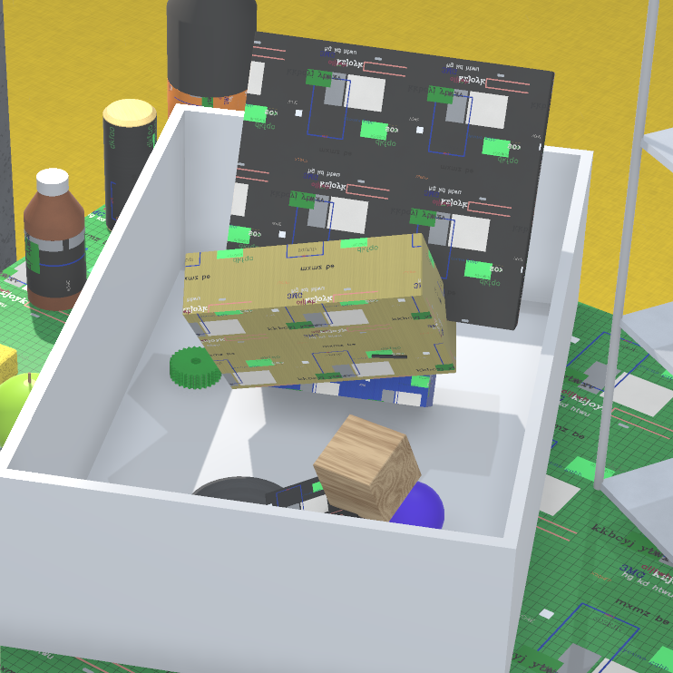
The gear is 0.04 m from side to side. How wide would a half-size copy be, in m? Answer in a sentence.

Going by the figure you gave, it's 0.02 m.

